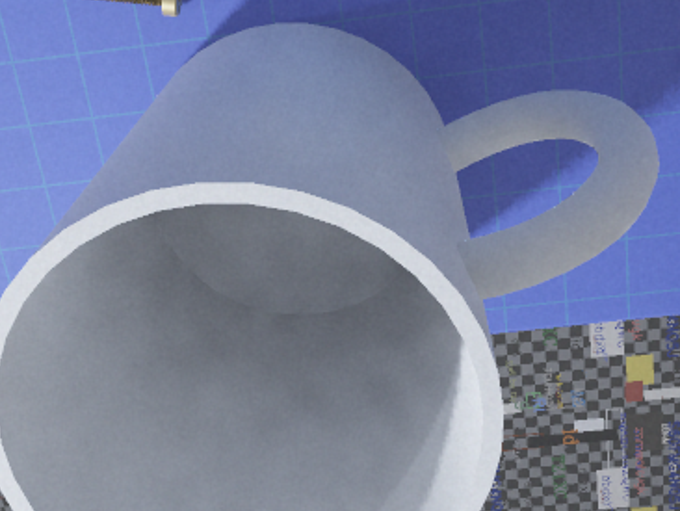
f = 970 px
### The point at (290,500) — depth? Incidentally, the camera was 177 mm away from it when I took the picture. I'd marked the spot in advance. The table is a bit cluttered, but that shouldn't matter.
177 mm.

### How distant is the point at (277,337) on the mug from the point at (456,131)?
~68 mm.

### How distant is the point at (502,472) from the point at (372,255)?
~1104 mm.

